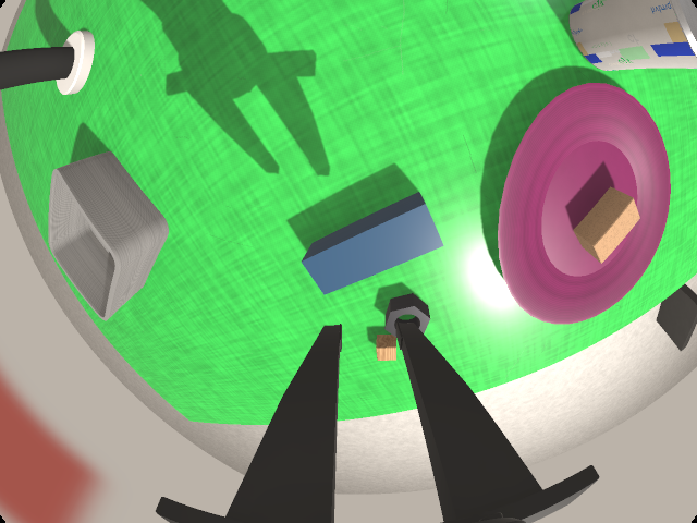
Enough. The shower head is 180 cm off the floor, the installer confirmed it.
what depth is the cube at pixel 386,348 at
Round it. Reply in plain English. It's 26 cm away.
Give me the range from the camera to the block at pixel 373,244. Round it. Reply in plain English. About 19 cm from the camera.
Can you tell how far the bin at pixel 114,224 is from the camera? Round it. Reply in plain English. I'd say 19 cm.
